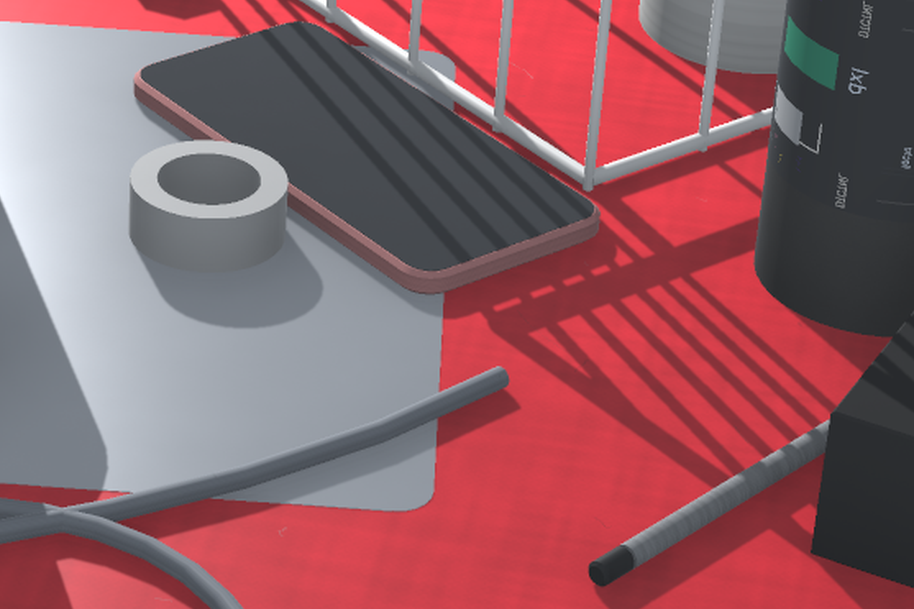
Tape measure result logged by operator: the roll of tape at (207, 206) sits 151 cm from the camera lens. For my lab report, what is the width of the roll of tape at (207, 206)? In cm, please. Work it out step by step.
Depth ≈ 151.0 cm, as given
Opposite edges: (130, 206), (286, 206)
Size in the image = 286 − 130 = 156 px
Focal length ≈ 3720 px
True size = depth × size in the image ÷ focal length = 151.0 × 156 ÷ 3720 = 6.3 cm
